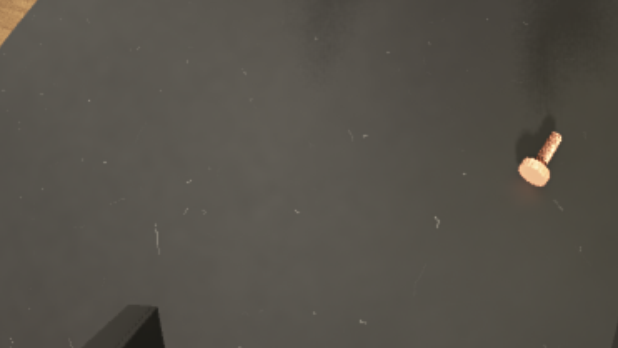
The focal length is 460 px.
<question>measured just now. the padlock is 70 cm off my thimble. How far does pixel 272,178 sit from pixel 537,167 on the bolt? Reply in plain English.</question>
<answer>They're about 12.7 cm apart.</answer>
